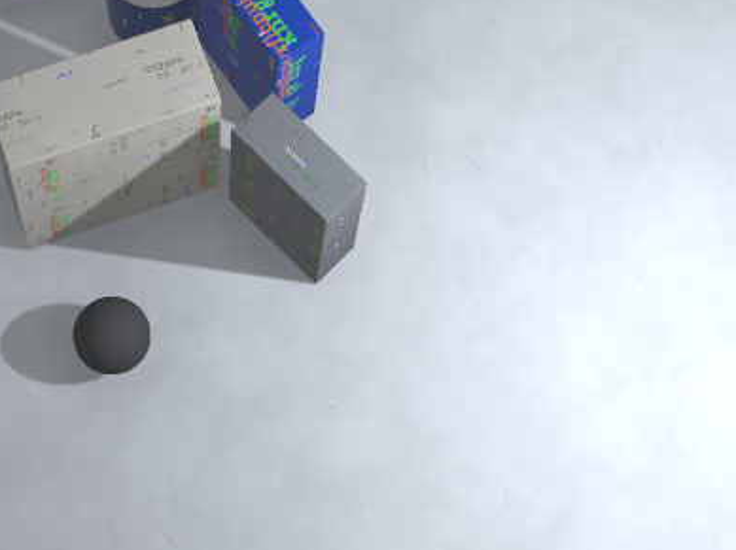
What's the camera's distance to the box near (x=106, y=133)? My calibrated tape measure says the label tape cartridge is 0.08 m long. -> The box near (x=106, y=133) has a depth from the camera of 1.7 m.
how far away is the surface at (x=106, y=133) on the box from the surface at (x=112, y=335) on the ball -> The surface at (x=112, y=335) on the ball and the surface at (x=106, y=133) on the box are 0.18 m apart.
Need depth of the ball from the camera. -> The scene depth at the ball is 1.81 m.
